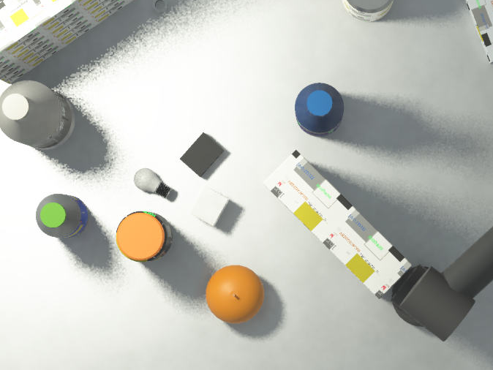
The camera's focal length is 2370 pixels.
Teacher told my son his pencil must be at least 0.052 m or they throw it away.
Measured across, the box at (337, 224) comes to 0.05 m.
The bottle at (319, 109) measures 0.06 m across.
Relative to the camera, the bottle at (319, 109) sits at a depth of 2.78 m.
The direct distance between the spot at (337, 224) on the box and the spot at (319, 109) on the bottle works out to 0.15 m.
